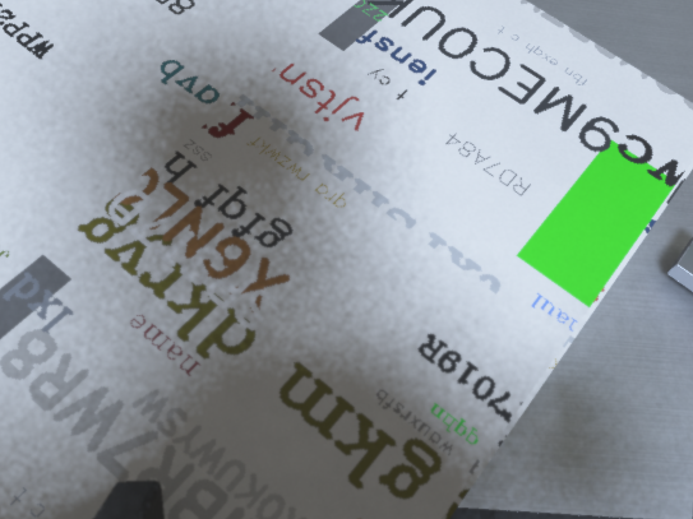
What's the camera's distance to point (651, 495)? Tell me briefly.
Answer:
About 13 cm from the camera.
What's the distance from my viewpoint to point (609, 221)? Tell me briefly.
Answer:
Around 12.7 cm.
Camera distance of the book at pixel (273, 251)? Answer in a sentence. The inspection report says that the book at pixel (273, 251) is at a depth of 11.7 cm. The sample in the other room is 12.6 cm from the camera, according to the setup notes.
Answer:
That's 11.7 cm.
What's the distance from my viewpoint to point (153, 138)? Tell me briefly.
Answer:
12.6 cm.
